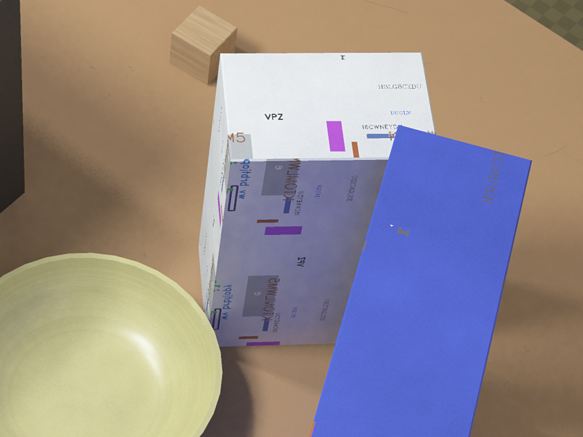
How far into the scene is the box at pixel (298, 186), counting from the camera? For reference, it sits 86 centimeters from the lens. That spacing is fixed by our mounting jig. 86 centimeters.
